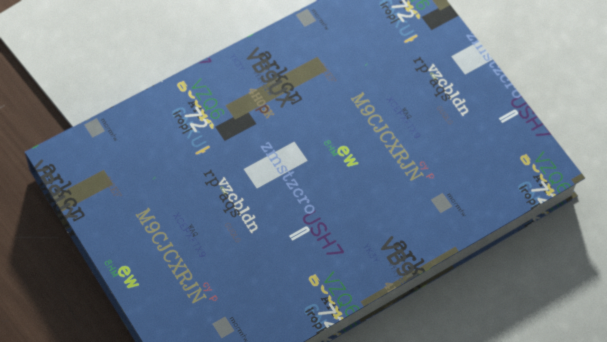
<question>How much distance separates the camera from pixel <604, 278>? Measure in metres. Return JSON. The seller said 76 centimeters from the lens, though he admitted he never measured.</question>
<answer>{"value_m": 0.64}</answer>
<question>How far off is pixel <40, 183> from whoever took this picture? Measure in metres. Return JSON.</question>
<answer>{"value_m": 0.65}</answer>
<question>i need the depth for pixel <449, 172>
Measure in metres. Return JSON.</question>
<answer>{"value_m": 0.64}</answer>
